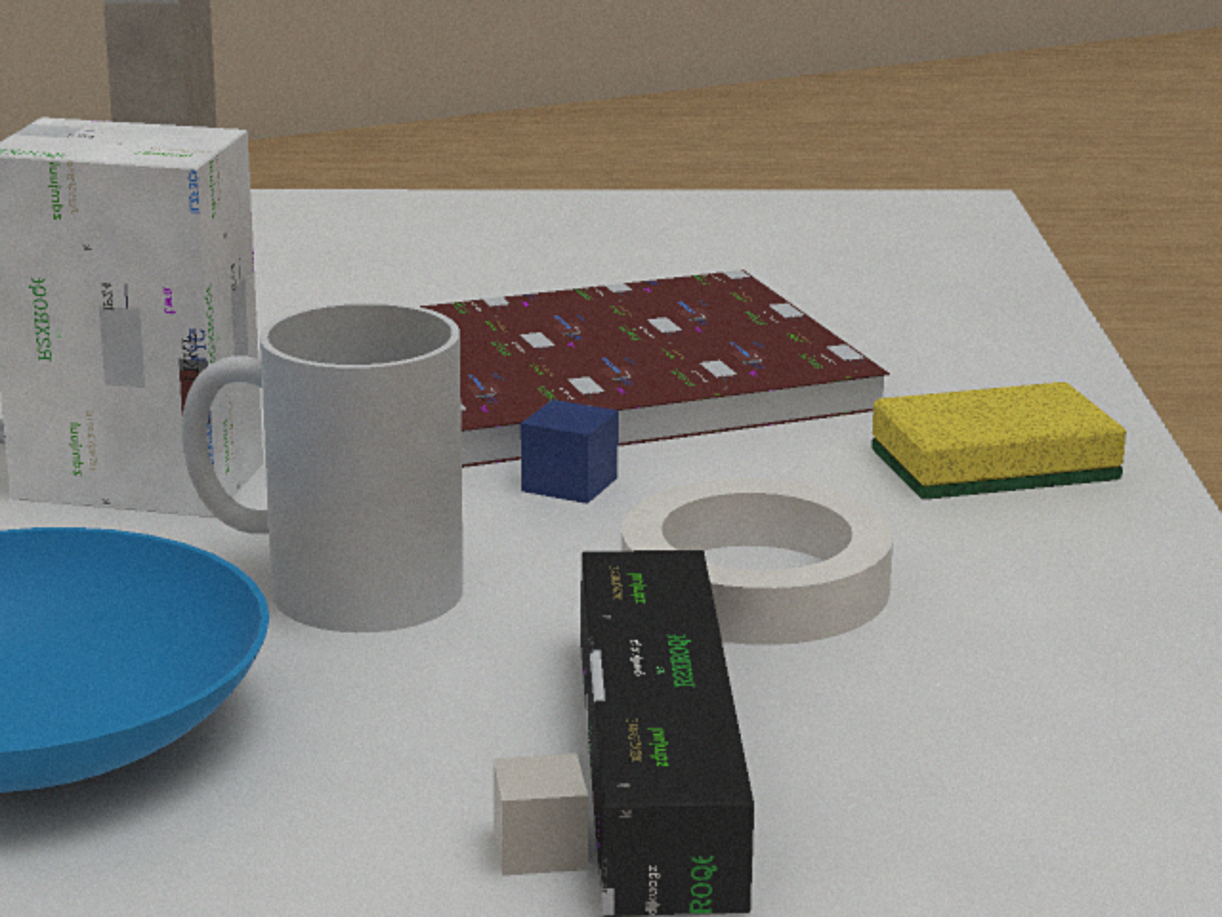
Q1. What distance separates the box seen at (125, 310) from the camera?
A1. 1011 millimetres

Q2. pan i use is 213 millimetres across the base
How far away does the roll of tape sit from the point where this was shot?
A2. 1013 millimetres

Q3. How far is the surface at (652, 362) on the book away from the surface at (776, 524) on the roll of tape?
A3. 180 millimetres

